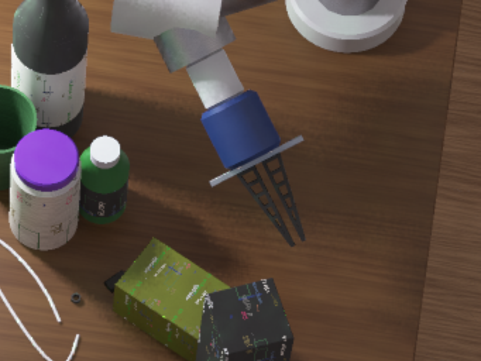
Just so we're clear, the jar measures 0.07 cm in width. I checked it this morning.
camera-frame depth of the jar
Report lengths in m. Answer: roughly 3.61 m
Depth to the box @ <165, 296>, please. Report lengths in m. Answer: roughly 3.63 m
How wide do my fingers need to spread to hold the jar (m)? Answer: It looks closer to 0.07 m, so I'd double-check that 0.07 cm.
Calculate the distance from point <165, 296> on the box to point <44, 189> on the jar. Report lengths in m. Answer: roughly 0.16 m
